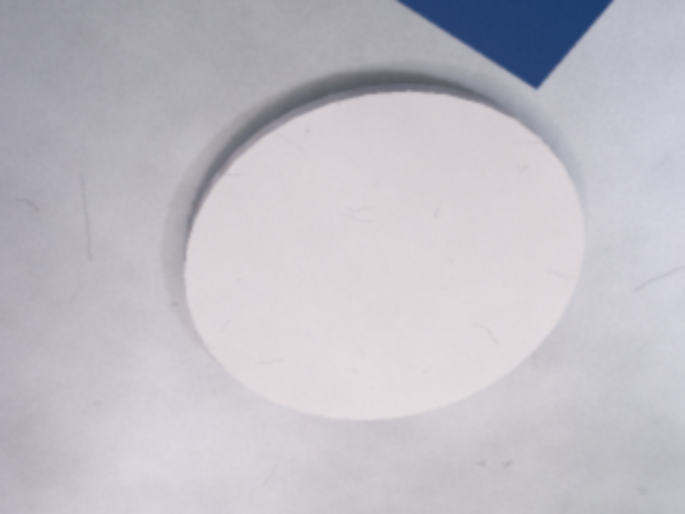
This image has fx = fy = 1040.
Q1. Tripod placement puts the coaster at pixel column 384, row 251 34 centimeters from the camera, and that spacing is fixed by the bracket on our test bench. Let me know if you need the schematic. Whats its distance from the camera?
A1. 34 centimeters

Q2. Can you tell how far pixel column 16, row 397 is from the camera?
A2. 36.3 centimeters

